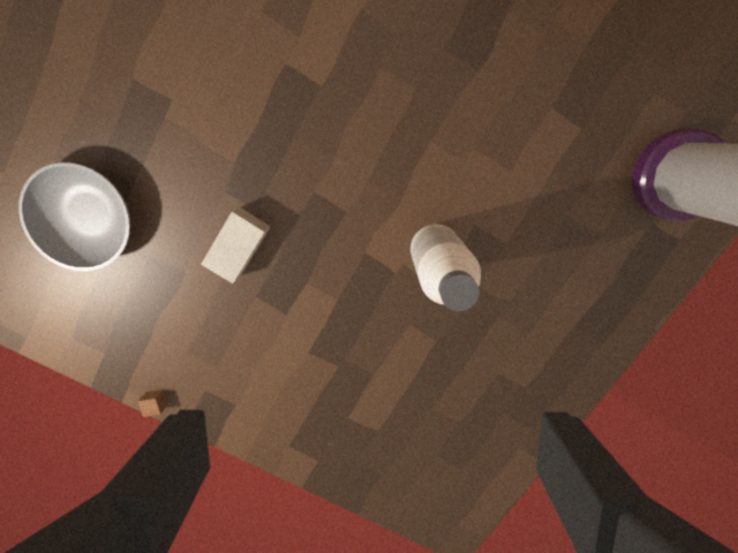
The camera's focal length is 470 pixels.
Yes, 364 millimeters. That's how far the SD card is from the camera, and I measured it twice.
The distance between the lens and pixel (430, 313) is 535 millimeters.
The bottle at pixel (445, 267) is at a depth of 387 millimeters.
